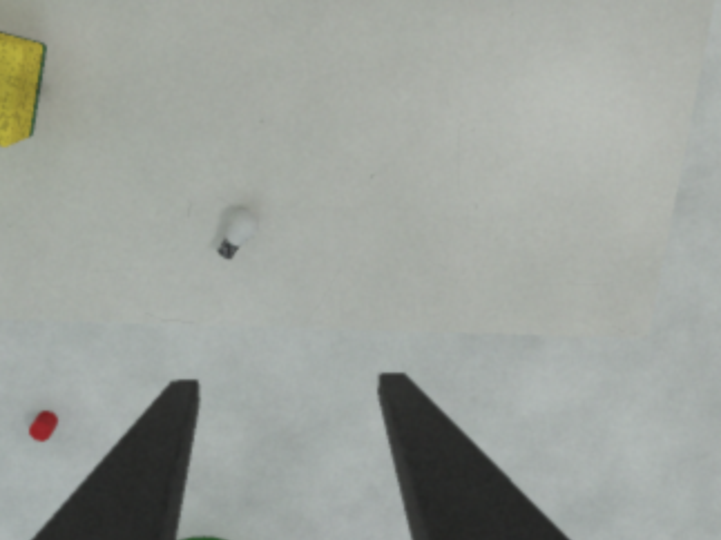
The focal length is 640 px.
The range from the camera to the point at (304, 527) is 51 cm.
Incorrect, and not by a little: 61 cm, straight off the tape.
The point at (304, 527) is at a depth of 61 cm.
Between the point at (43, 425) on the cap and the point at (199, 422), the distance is 13 cm.
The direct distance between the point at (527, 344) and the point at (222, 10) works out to 37 cm.
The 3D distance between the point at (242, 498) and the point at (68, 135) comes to 35 cm.
